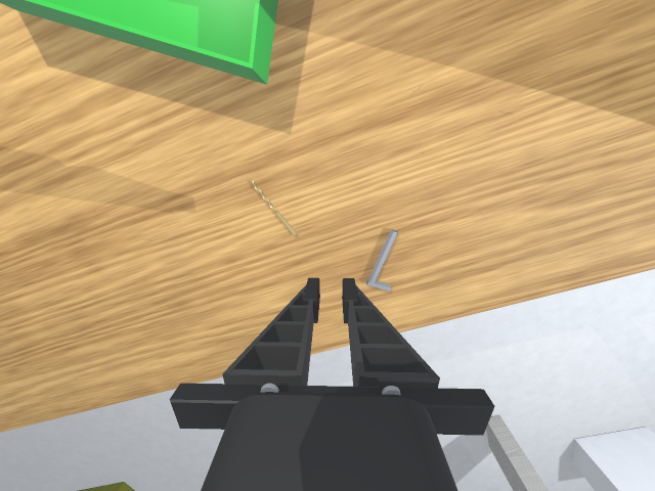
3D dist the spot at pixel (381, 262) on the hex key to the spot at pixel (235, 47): 8.3 inches
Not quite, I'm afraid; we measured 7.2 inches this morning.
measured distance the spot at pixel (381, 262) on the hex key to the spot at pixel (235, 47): 7.2 inches
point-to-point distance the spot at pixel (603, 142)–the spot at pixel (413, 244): 5.9 inches
